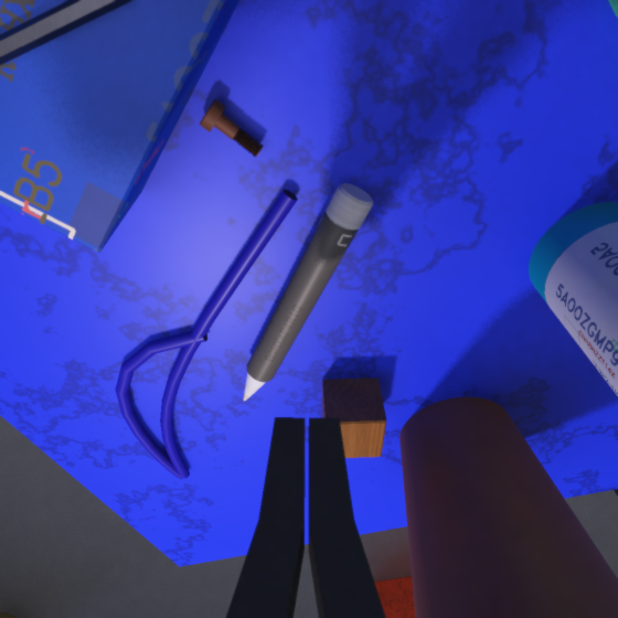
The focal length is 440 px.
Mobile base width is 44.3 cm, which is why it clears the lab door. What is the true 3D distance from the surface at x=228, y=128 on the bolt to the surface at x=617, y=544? approximately 285.4 cm
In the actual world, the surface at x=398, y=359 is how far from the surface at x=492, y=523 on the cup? approximately 7.8 cm
